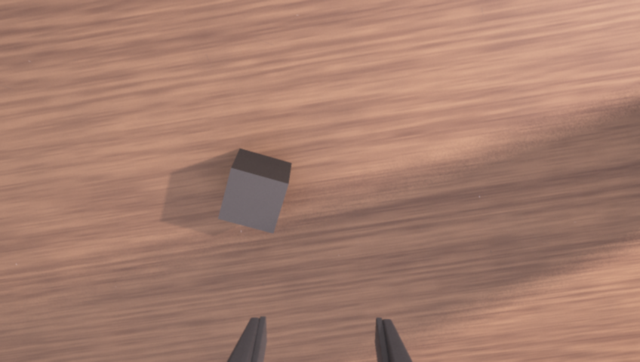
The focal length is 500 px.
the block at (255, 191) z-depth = 35 centimetres
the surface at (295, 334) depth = 45 centimetres
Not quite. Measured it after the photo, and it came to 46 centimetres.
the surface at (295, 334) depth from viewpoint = 46 centimetres
